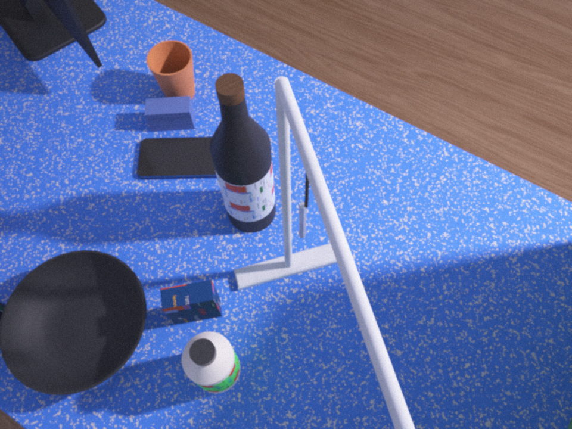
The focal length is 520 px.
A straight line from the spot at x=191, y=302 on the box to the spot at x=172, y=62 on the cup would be 44 cm long.
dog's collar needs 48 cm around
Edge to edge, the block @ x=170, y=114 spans 5 cm.
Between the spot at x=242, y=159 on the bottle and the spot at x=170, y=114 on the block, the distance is 28 cm.
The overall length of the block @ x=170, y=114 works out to 8 cm.
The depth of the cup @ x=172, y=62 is 88 cm.
